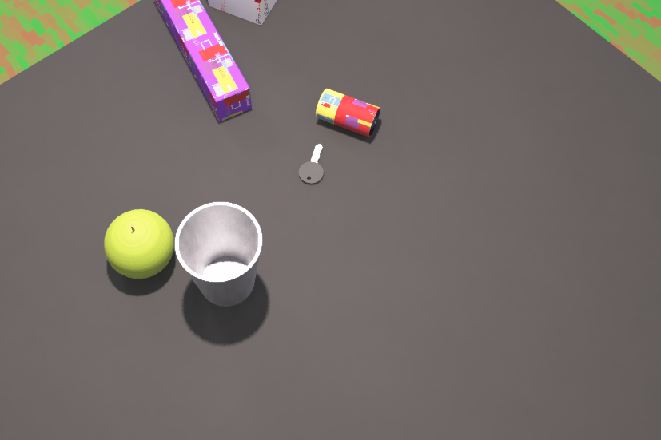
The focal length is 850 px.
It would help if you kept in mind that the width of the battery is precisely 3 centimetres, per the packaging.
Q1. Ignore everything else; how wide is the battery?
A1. 3 centimetres.

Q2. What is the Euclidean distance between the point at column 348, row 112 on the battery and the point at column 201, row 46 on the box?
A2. 17 centimetres.

